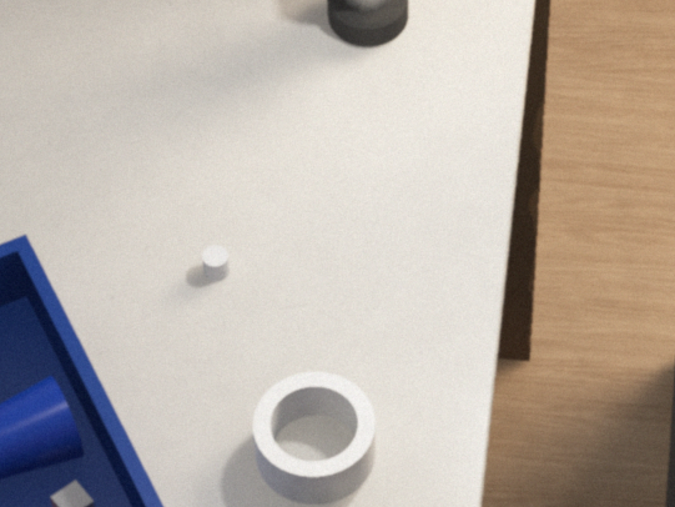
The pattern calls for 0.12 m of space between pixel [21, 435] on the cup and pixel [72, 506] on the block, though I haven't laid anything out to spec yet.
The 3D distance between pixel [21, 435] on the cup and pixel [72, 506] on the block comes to 0.07 m.
